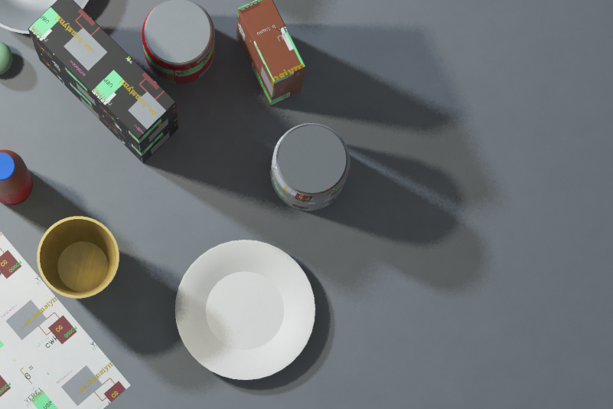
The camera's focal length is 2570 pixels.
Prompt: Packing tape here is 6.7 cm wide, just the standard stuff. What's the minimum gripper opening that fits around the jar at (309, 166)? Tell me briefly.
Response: Maybe 8 cm.

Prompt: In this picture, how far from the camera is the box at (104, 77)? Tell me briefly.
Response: 279 cm from the camera.

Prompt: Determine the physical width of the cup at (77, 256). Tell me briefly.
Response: Somewhere near 9 cm.

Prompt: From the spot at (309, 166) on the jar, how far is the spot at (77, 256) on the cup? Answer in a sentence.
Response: That's roughly 30 cm.

